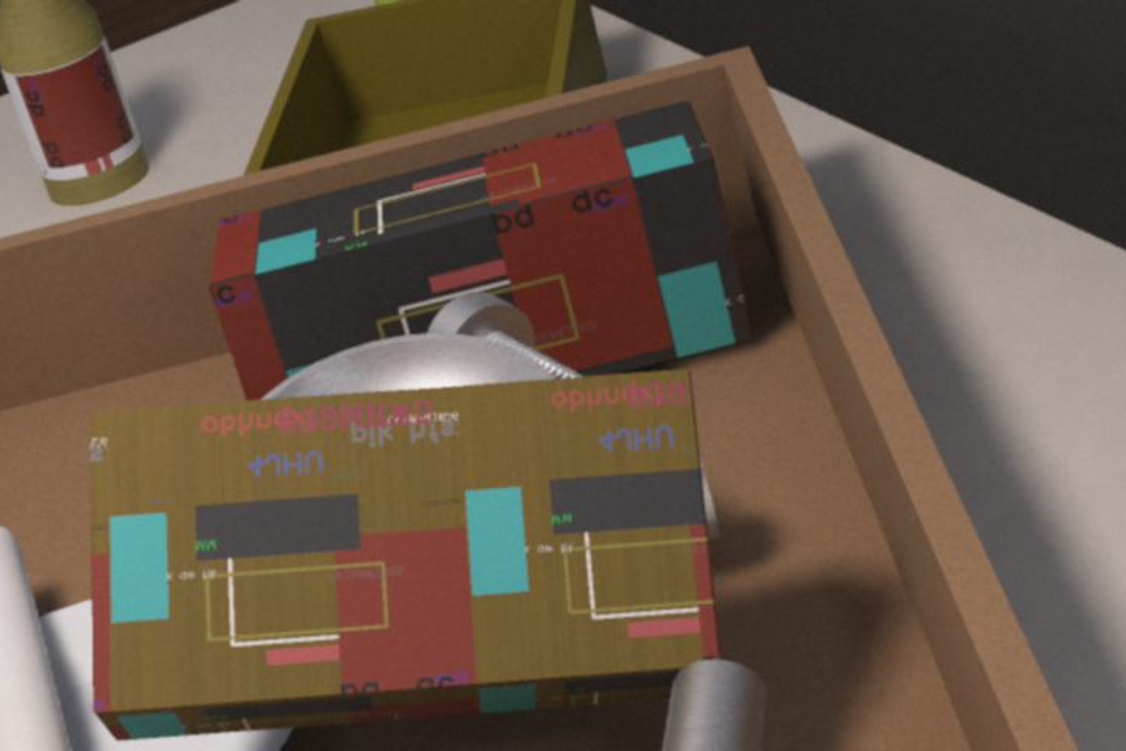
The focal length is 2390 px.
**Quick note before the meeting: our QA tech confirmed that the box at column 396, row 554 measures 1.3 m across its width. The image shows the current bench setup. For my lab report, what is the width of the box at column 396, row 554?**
It looks closer to 0.094 m, so I'd double-check that 1.3 m.

